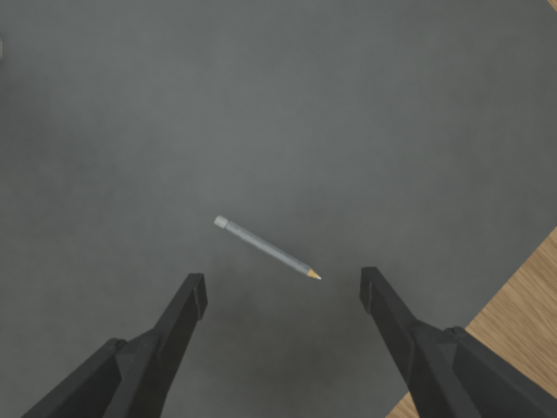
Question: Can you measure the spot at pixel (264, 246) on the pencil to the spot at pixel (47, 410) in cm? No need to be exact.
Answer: 16

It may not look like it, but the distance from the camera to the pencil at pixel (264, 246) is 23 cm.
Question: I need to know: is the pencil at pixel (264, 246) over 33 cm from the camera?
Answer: no

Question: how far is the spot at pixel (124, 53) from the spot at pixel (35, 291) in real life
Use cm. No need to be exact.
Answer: 21

